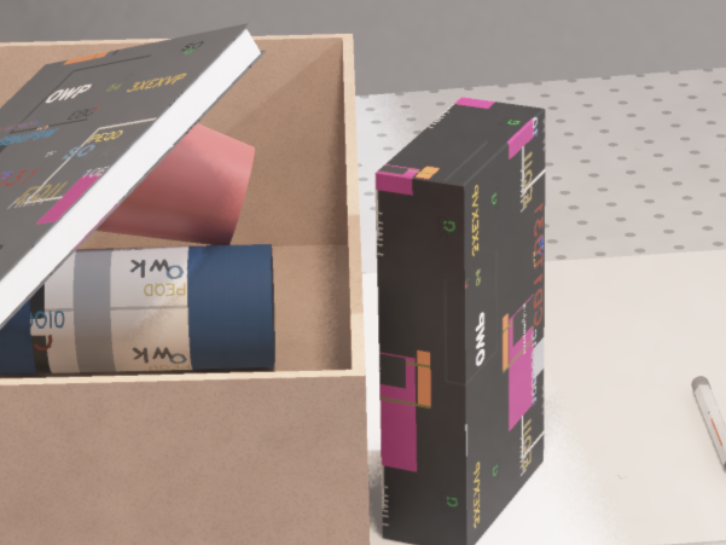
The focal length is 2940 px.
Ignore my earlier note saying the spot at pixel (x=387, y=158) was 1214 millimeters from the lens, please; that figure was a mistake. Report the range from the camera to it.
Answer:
1688 millimeters.
